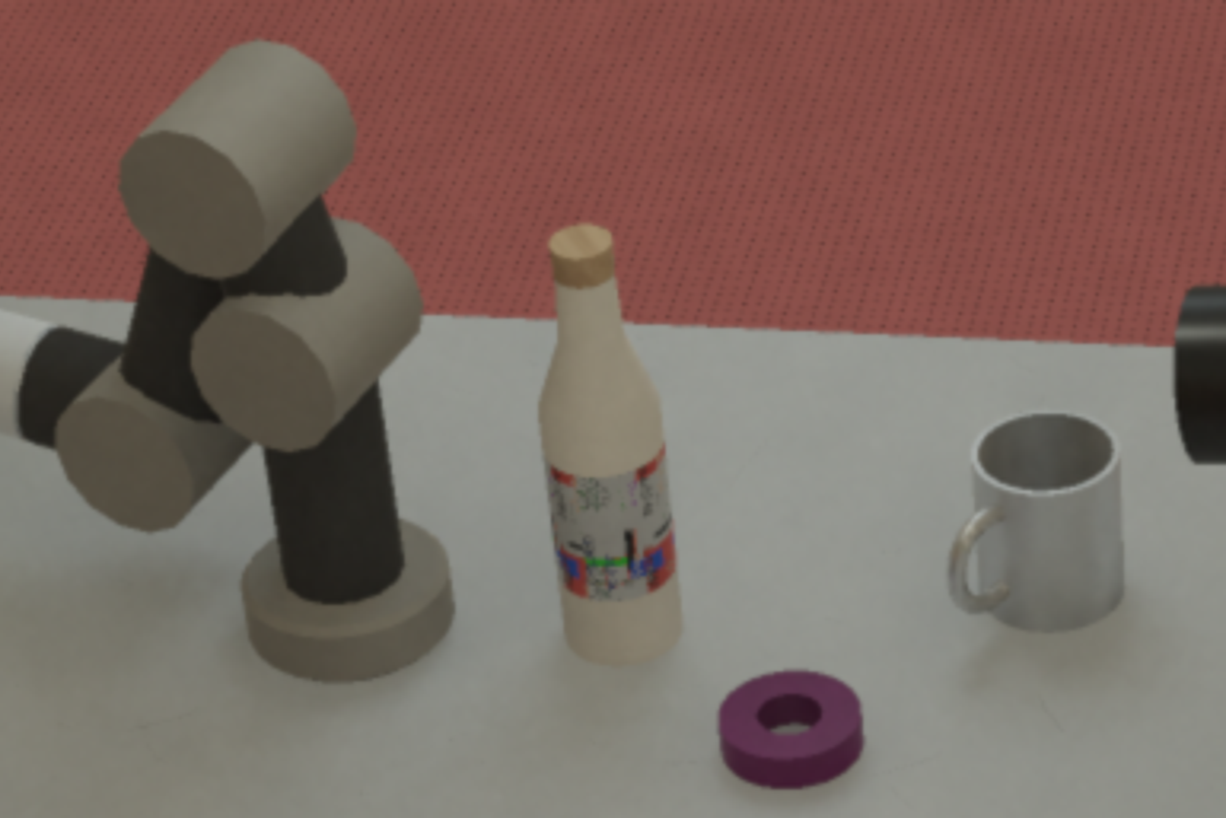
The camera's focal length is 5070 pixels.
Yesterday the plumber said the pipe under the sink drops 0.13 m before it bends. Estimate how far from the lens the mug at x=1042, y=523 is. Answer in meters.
2.49 m.
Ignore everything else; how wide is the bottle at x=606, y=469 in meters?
0.06 m.
